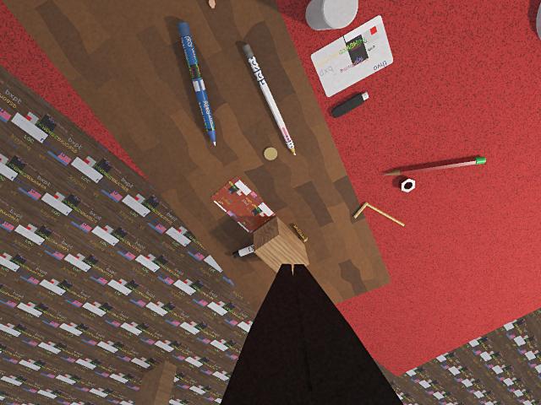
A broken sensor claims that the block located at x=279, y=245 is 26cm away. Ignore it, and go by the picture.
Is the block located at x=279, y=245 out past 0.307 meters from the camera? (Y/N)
Y
